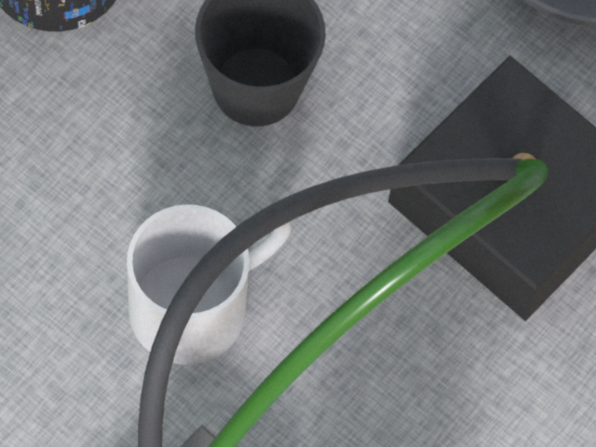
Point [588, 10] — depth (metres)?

about 1.73 meters

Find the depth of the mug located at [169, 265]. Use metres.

about 1.66 meters

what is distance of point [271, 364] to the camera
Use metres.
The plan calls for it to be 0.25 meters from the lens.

about 1.65 meters

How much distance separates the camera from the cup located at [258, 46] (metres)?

about 1.72 meters

